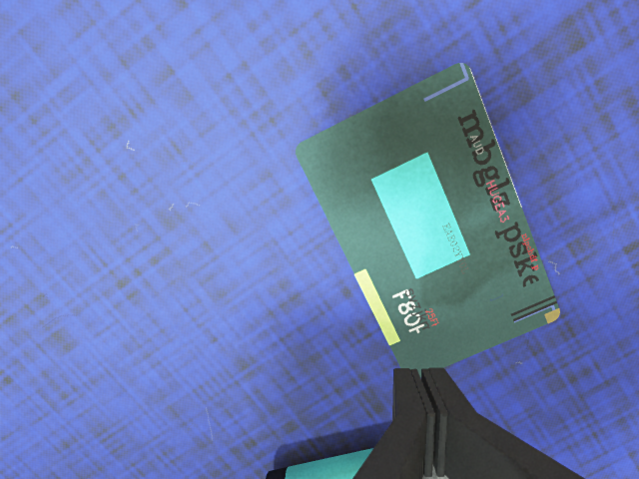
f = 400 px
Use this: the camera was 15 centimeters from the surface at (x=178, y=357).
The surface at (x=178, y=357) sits 15 centimeters from the camera.
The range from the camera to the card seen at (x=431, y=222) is 14 centimeters.
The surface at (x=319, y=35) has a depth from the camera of 12 centimeters.
